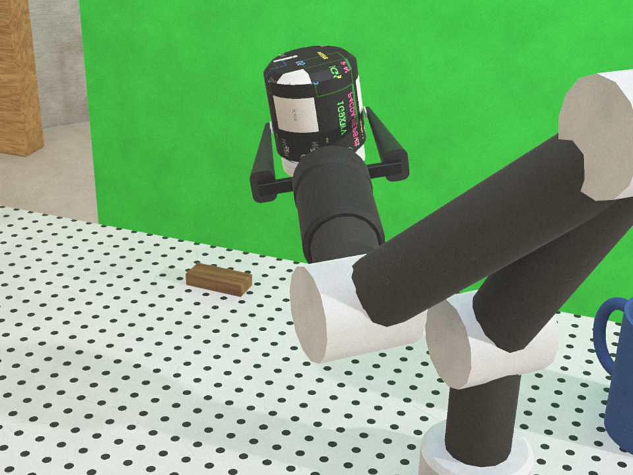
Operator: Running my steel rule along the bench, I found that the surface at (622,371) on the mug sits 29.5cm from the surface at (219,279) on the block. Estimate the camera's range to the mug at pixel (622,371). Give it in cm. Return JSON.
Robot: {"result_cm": 55}
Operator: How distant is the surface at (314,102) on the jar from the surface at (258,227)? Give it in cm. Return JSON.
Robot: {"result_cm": 39.1}
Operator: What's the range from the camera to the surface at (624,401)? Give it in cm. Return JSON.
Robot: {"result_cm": 55.1}
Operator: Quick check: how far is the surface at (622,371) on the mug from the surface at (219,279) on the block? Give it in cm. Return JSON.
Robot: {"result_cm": 29.5}
